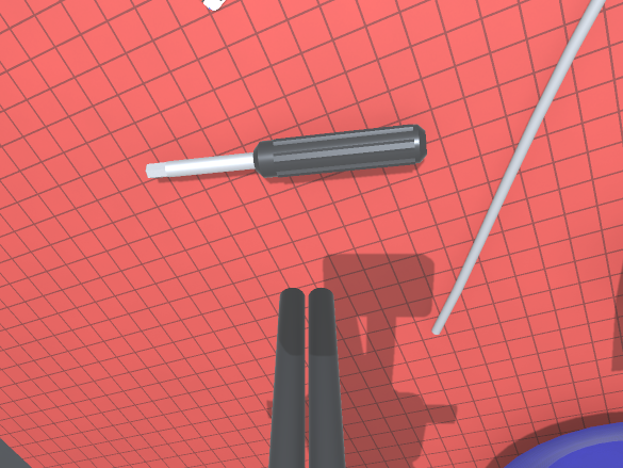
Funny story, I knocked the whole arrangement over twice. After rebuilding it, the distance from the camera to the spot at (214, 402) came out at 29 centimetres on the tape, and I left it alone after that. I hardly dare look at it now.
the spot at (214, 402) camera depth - 29 centimetres
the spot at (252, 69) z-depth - 19 centimetres
